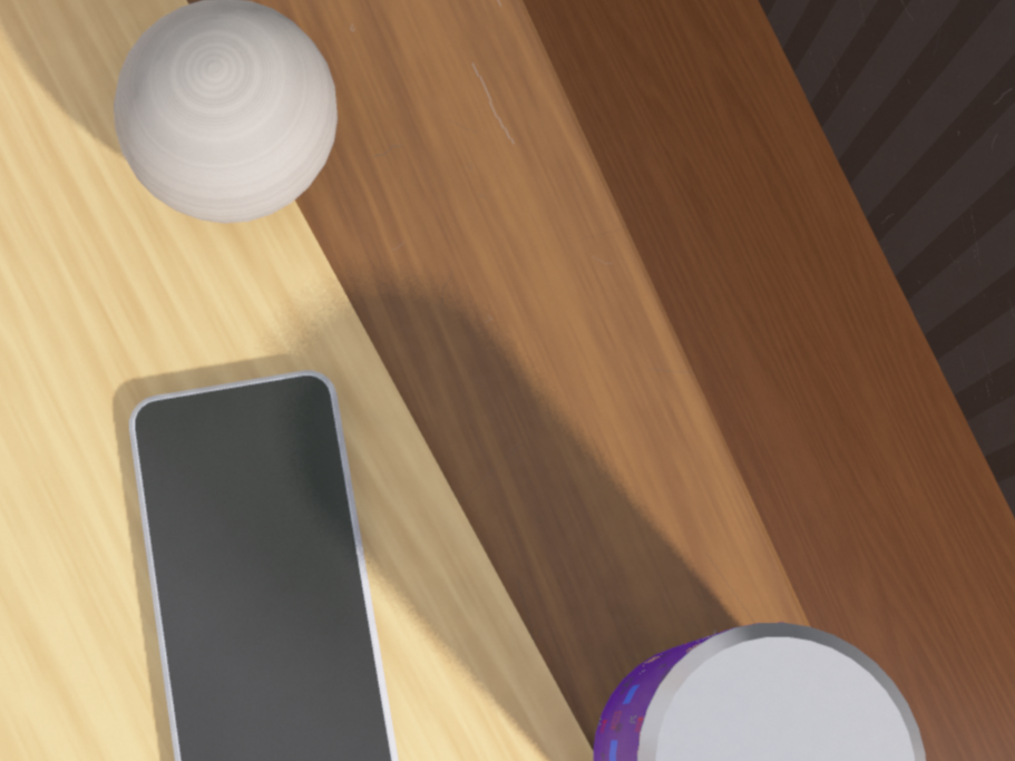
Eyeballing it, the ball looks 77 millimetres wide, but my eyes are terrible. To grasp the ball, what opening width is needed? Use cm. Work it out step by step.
Depth ≈ 53.4 cm
Edges: (145, 31), (304, 189)
Span in pixels = √((304 - 145)² + (189 - 31)²) = 224 px
Focal length ≈ 1690 px
Real span = depth · span in pixels / focal length = 53.4 · 224 / 1690 = 7.1 cm
